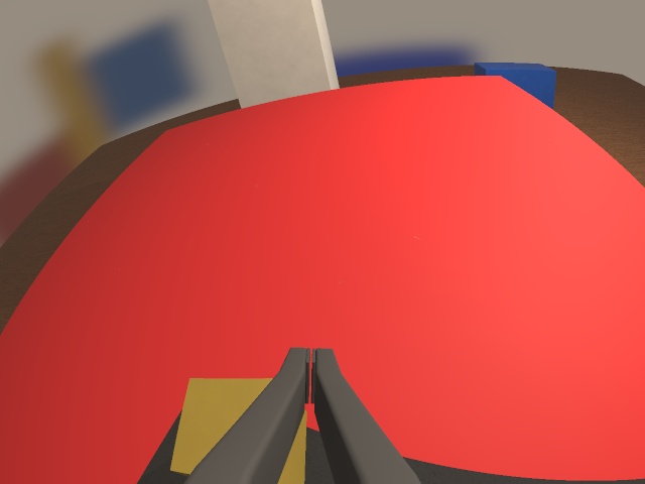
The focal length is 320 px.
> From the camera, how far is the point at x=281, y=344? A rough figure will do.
around 24 cm
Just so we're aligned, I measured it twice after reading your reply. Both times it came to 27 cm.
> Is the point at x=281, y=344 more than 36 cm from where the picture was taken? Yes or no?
no
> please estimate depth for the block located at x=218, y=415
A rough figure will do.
around 16 cm
